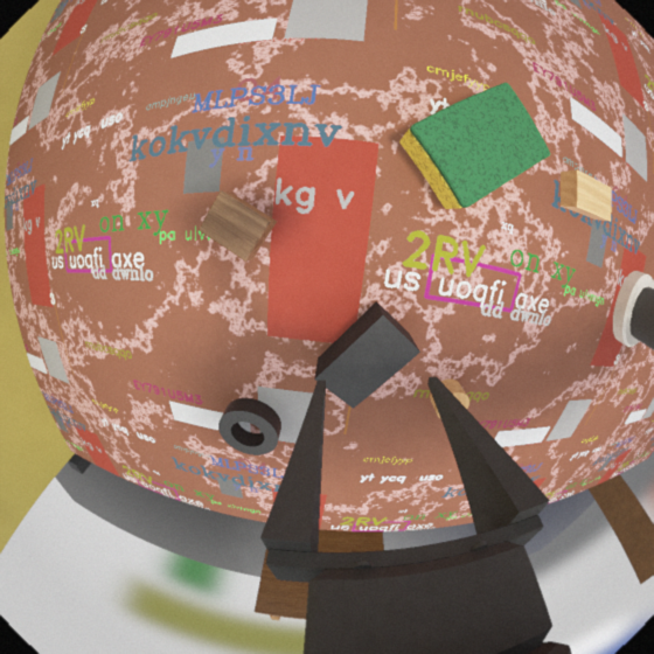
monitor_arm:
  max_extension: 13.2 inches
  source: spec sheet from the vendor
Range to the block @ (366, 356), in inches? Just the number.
6.9

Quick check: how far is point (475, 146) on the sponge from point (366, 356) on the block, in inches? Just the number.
6

